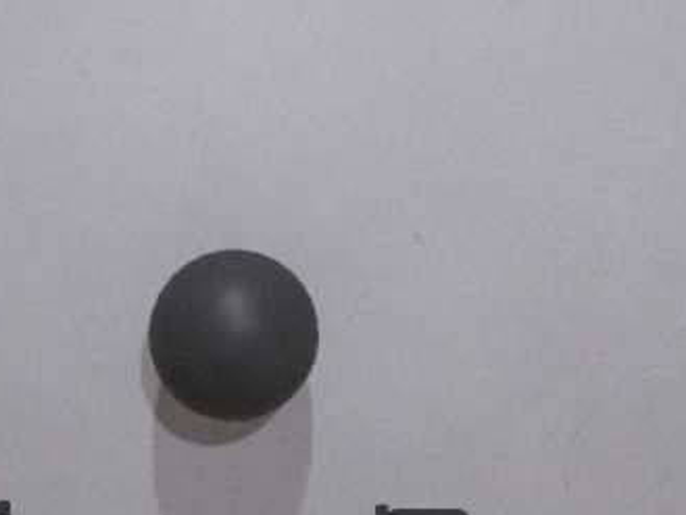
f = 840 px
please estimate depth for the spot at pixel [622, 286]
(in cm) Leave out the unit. 23.8
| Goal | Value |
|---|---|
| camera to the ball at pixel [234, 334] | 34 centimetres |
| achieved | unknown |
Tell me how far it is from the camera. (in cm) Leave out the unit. 19.1
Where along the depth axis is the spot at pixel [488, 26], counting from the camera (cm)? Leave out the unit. 22.1
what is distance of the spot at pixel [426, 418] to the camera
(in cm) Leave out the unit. 24.3
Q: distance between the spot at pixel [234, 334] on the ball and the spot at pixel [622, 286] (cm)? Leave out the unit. 11.2
